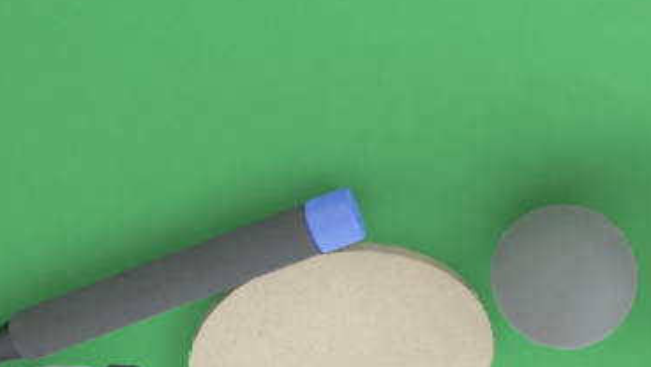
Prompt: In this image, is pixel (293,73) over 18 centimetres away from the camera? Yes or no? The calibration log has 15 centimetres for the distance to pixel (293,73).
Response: No.

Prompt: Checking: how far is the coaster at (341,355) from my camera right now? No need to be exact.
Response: 19 centimetres.

